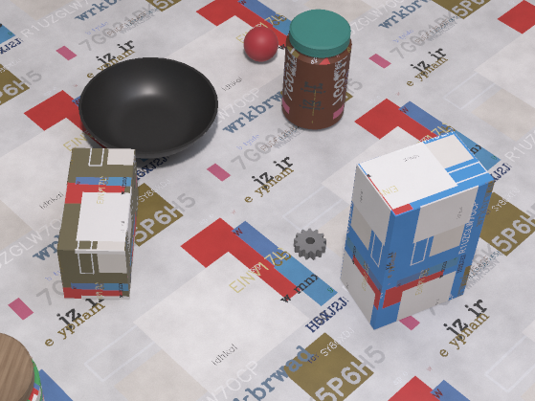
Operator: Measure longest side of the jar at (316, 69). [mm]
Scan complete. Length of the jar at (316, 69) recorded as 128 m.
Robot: It looks closer to 128 millimetres, so I'd double-check that 128 m.
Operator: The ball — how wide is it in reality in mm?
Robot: 39 millimetres
